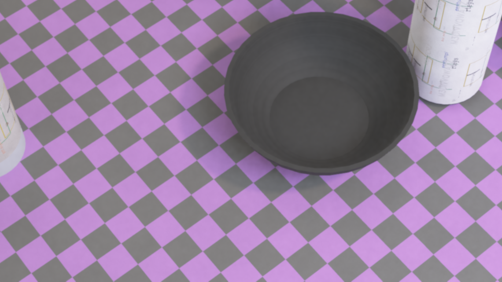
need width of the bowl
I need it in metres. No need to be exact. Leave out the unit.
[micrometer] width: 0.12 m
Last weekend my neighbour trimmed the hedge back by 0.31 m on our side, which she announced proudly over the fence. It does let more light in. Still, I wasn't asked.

0.12

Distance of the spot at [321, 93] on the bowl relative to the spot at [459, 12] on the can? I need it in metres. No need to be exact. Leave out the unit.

0.12

